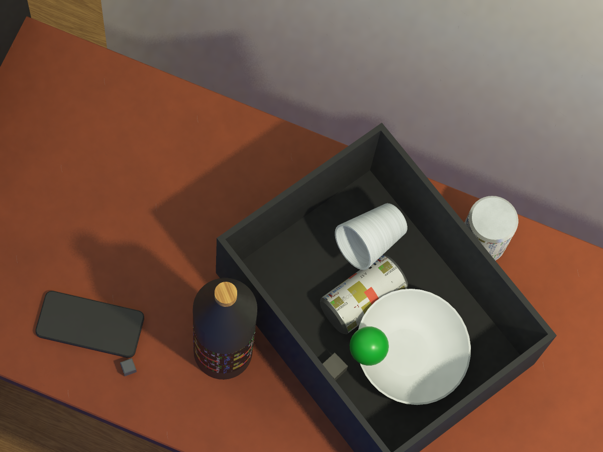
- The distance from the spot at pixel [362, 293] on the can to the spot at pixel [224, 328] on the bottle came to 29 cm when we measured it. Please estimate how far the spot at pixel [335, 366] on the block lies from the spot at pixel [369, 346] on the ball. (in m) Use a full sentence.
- As the crow flies, the spot at pixel [335, 366] on the block to the spot at pixel [369, 346] on the ball is 0.1 meters.
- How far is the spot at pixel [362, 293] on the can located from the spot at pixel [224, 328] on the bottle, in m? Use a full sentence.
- A string stretched from the spot at pixel [362, 293] on the can to the spot at pixel [224, 328] on the bottle would measure 0.29 meters.
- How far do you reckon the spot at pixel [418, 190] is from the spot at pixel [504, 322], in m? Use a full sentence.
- In the real scene, the spot at pixel [418, 190] and the spot at pixel [504, 322] are separated by 0.23 meters, point to point.
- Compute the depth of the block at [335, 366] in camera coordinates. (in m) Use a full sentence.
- Seen from the camera, the block at [335, 366] lies at a depth of 2.43 meters.
